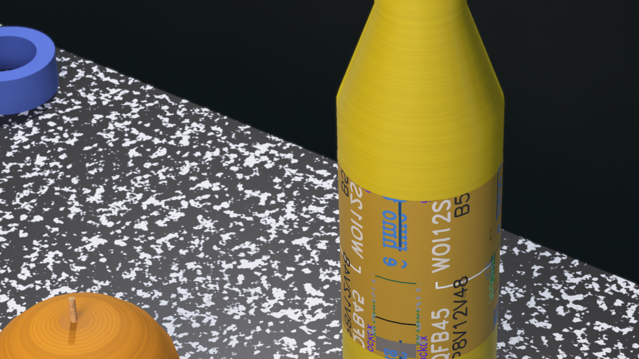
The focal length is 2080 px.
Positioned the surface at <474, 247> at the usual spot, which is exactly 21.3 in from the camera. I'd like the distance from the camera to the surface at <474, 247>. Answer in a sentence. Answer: You said it's 21.3 in.
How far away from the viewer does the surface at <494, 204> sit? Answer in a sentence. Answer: The camera is 21.3 in from the surface at <494, 204>.
